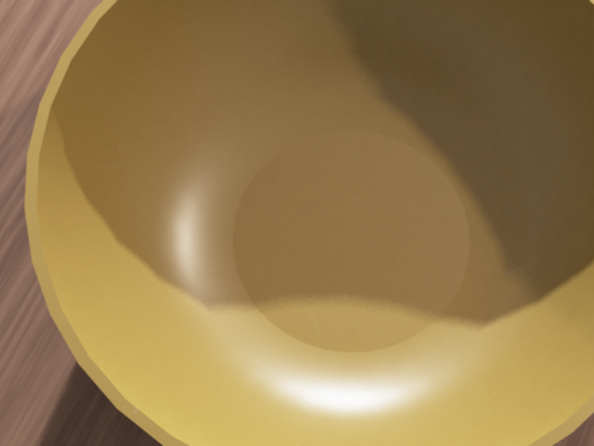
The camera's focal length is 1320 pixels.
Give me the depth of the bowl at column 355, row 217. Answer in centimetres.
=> 38.1
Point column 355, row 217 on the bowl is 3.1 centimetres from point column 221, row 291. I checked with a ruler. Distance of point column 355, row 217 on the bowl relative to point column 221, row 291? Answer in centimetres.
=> 3.1
